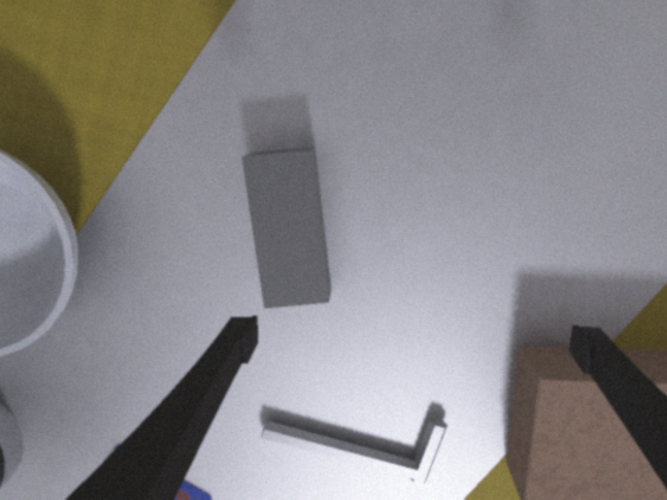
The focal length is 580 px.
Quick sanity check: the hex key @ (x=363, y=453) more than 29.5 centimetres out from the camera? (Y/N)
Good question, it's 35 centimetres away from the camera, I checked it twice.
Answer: Y.
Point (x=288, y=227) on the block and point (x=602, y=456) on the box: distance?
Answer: It comes to 20.8 centimetres.
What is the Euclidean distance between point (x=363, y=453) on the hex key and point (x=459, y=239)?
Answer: It comes to 14.1 centimetres.
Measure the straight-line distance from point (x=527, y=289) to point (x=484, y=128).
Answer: 9.5 centimetres
